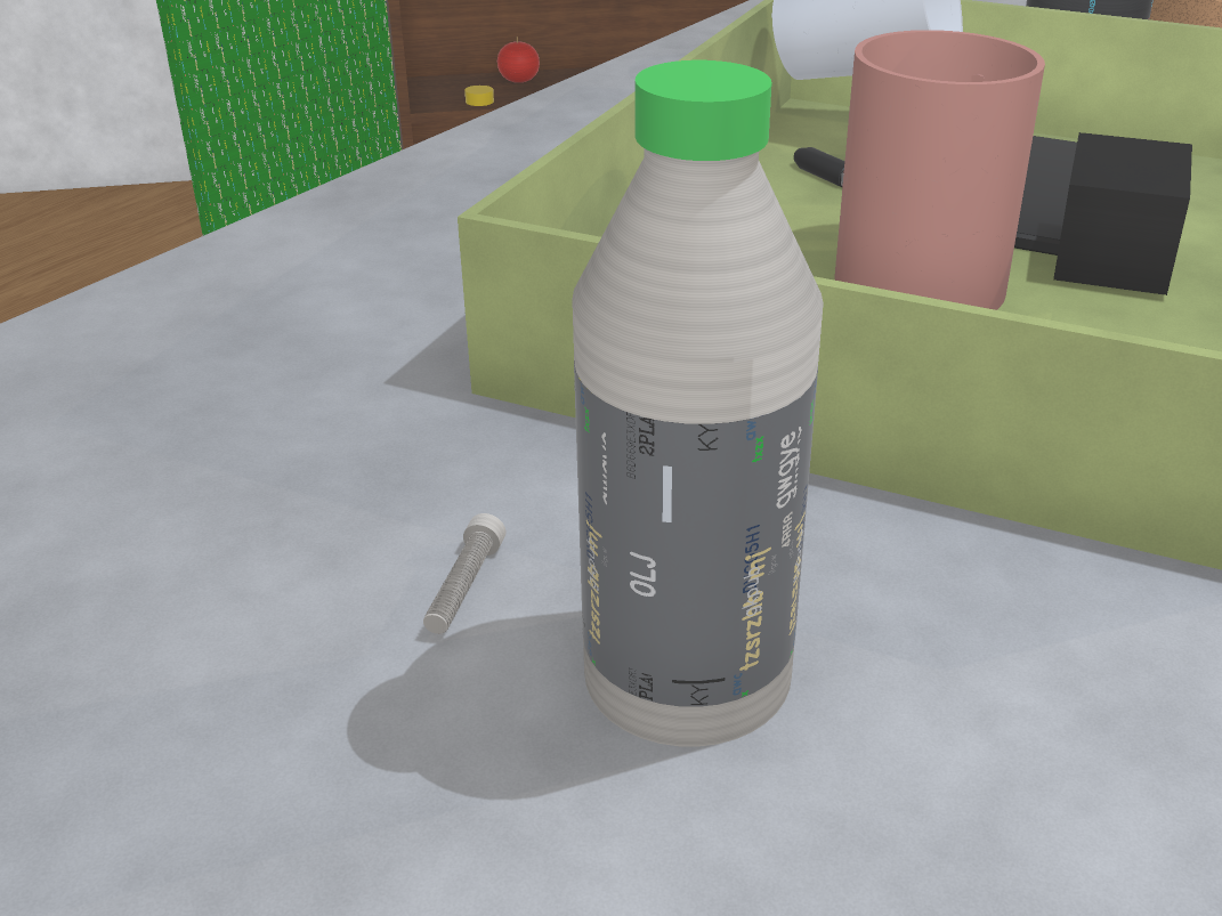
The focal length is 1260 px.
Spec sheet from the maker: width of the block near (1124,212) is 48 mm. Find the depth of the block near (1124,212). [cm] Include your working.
True size ≈ 4.8 cm (given)
Endpoints: (1067, 202), (1183, 222)
Size in pixels = √((1183 - 1067)² + (222 - 202)²) = 118 px
Depth = focal length × true size / size in pixels = 1260 × 4.8 / 118 = 51.3 cm
